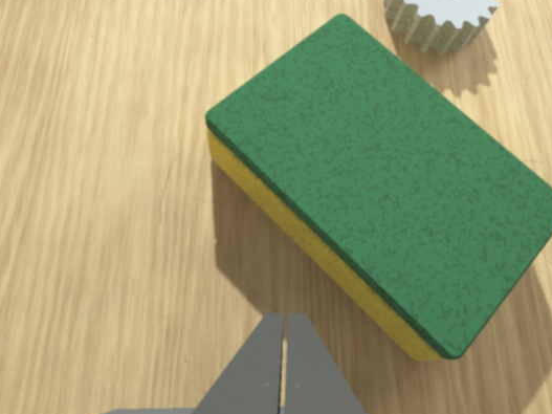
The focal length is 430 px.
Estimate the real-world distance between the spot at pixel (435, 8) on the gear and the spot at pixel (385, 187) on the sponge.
97 millimeters
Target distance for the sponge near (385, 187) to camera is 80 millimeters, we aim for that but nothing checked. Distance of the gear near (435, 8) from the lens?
183 millimeters
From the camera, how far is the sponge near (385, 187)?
138 millimeters
